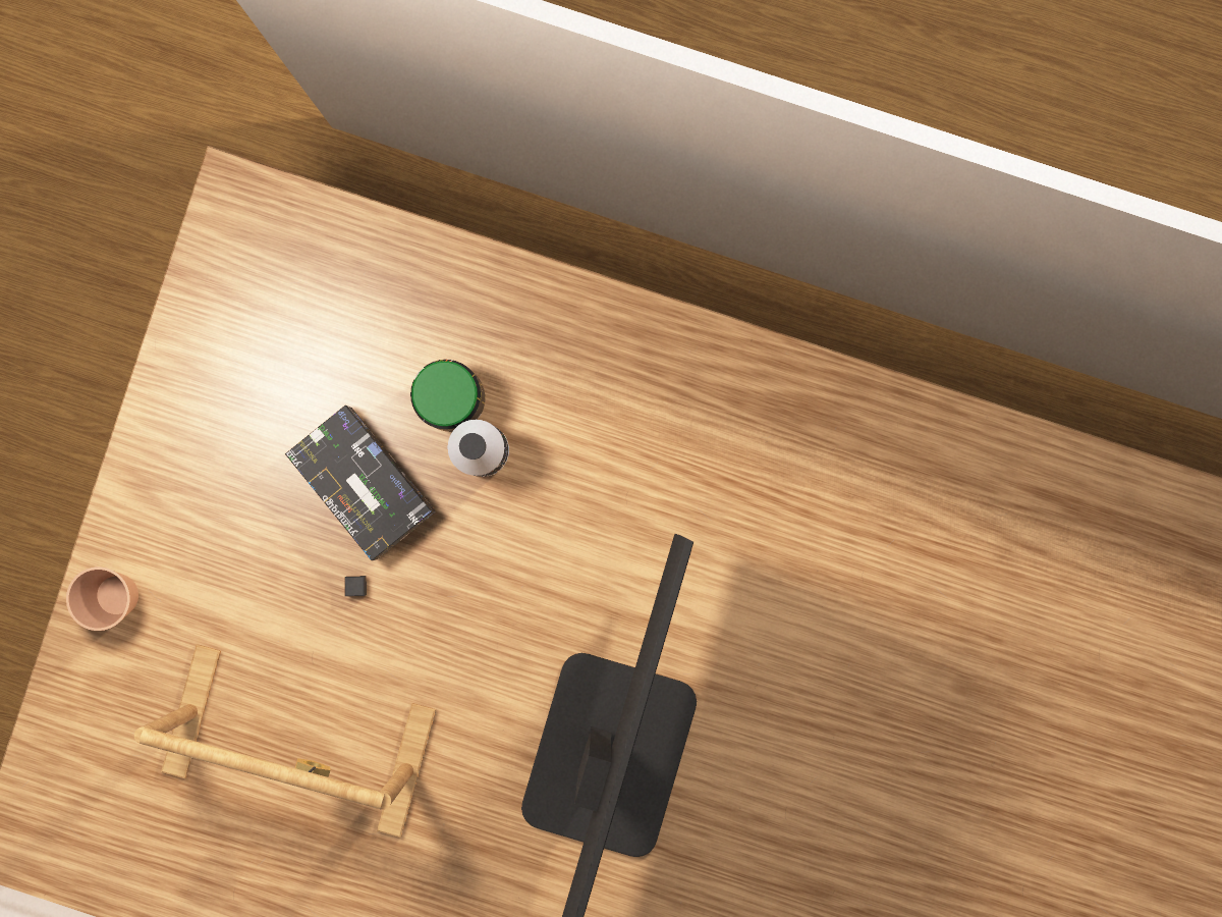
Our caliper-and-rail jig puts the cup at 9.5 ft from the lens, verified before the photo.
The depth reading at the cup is 9.5 ft.
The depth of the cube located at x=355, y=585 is 9.4 ft.
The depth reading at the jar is 9.1 ft.
